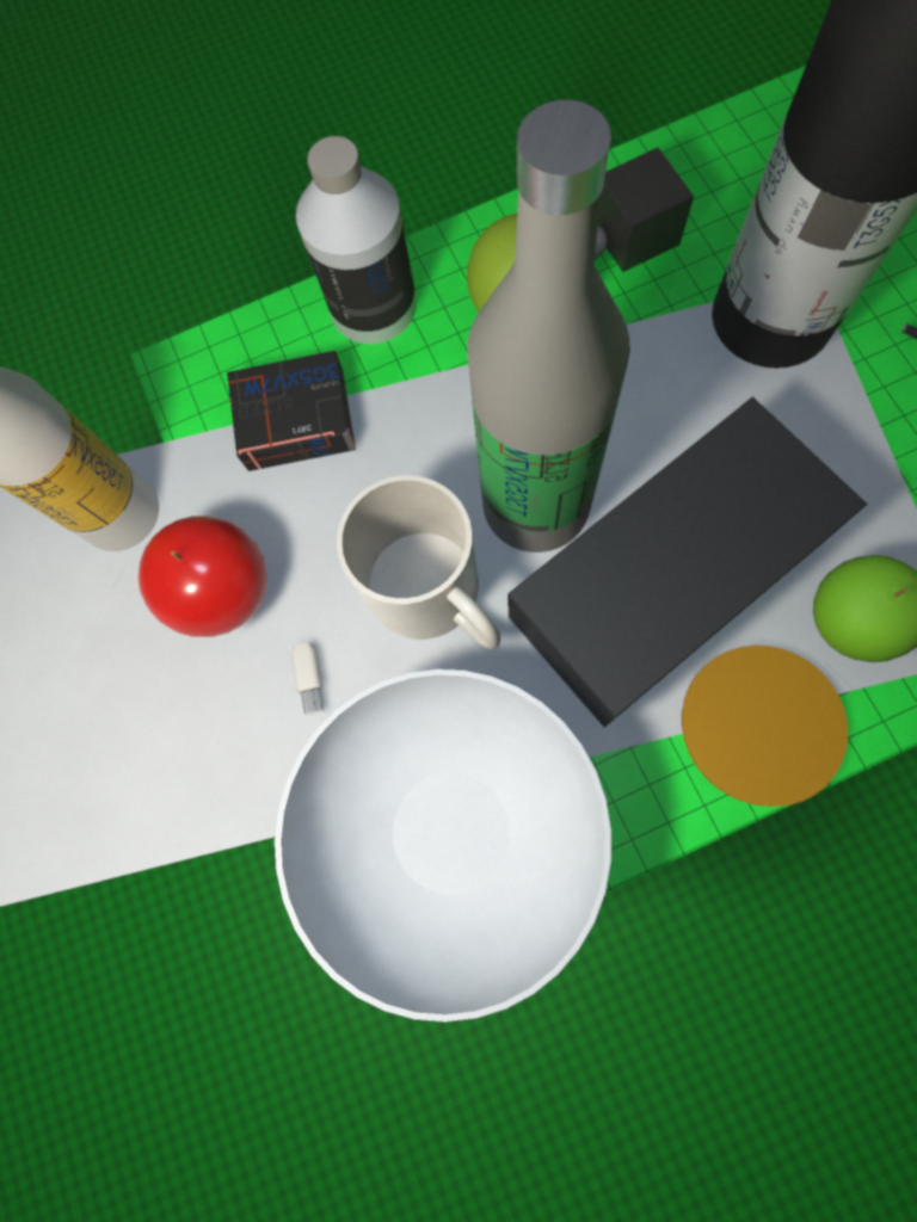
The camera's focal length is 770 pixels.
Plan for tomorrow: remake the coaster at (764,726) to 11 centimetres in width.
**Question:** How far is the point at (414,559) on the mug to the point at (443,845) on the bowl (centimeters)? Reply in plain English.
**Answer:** The vector from the point at (414,559) on the mug to the point at (443,845) on the bowl has a length of 19.1 centimetres.

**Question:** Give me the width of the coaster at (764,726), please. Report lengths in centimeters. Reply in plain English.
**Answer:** The physical width of the coaster at (764,726) comes out to 10.2 centimetres.

